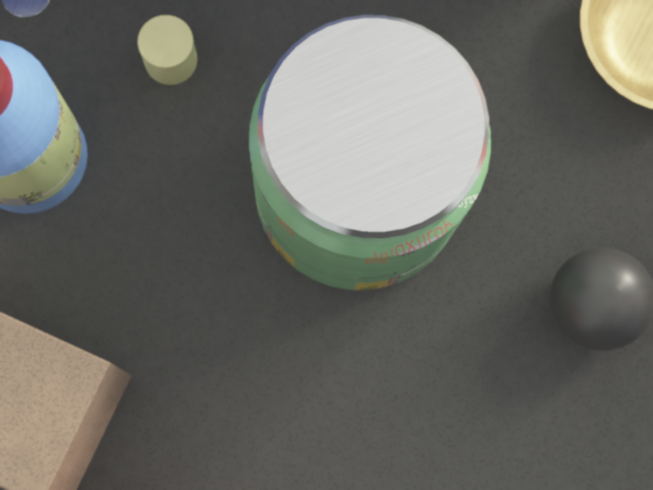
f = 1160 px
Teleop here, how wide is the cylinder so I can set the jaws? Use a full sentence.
Edge to edge, the cylinder spans 0.023 metres.
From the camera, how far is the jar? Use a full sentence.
The jar has a depth from the camera of 0.407 metres.
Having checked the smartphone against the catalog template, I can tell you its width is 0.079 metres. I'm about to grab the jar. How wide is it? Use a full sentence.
The span of the jar from edge to edge is 0.087 metres.
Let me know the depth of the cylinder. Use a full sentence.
In camera coordinates, the cylinder has a depth of 0.495 metres.
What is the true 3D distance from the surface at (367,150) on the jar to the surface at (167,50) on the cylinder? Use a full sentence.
The segment joining the surface at (367,150) on the jar and the surface at (167,50) on the cylinder has a length of 0.13 metres.
